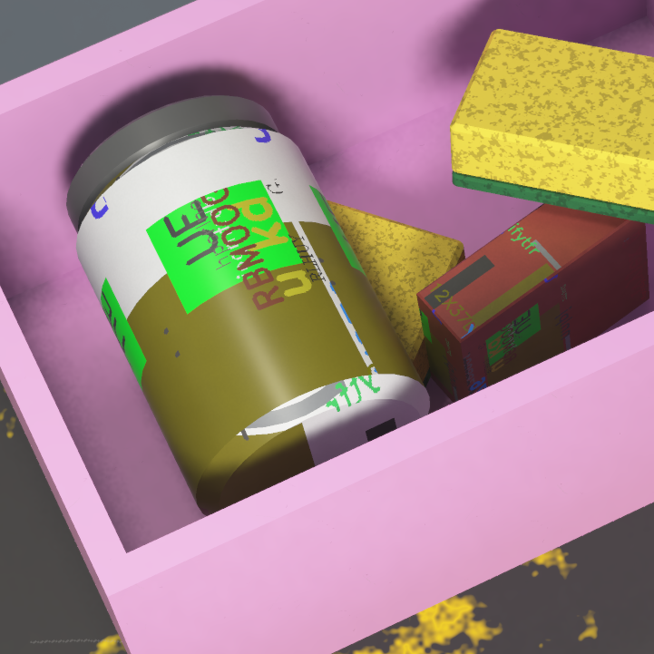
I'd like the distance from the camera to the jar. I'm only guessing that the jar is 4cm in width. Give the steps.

Actual size ~ 8.7 cm
Opposite edges: (119, 344), (345, 236)
Size in pixels = sqrt((345 - 119)**2 + (344 - 236)**2) = 250 px
Focal length ~ 3360 px
Distance from the camera = focal length * actual size / size in pixels = 3360 * 8.7 / 250 = 116.9 cm
